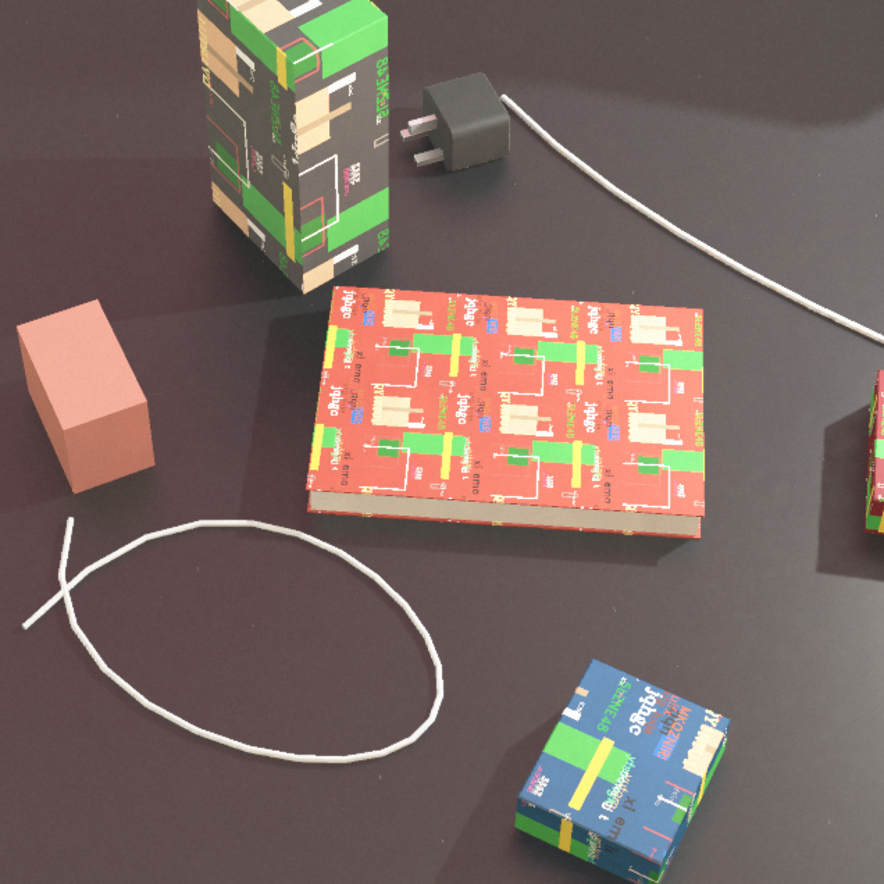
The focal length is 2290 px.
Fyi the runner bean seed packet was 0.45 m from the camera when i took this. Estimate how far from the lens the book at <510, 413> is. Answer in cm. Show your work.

Actual size ≈ 20.3 cm
Edge pixels: (319, 398), (702, 424)
Size in the image = √((702 − 319)² + (424 − 398)²) = 384 px
Depth = focal length × actual size / size in the image = 2290 × 20.3 / 384 = 121.1 cm
